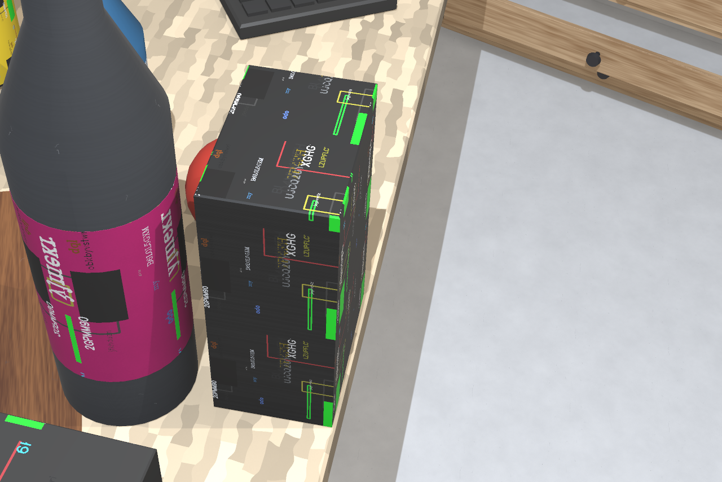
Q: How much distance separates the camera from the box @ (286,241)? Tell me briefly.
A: It's about 48.8 cm away.
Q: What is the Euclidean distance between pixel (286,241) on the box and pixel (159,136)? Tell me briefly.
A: Estimated: 7.3 cm.
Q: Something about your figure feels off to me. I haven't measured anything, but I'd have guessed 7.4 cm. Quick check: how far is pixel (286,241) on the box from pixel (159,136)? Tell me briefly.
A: 7.3 cm
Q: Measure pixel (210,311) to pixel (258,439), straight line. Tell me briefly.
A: They're about 8.8 cm apart.
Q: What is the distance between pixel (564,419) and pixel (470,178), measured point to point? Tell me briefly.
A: roughly 54.6 cm
